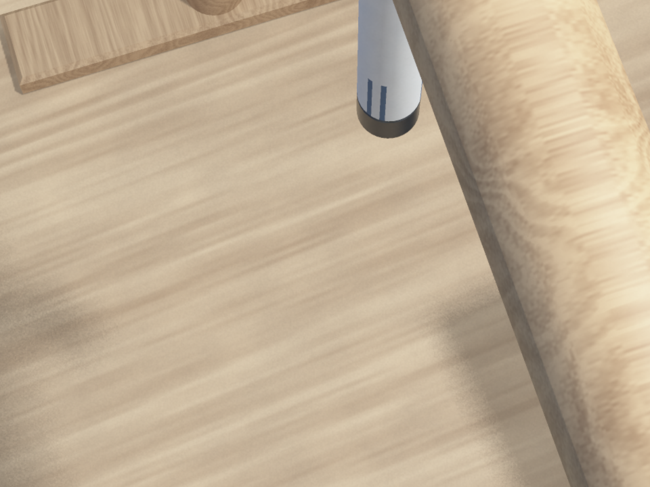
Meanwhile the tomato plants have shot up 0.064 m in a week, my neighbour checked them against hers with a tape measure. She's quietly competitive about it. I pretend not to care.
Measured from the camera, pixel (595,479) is 0.201 m away.
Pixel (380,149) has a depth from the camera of 0.681 m.
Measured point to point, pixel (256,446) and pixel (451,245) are 0.102 m apart.
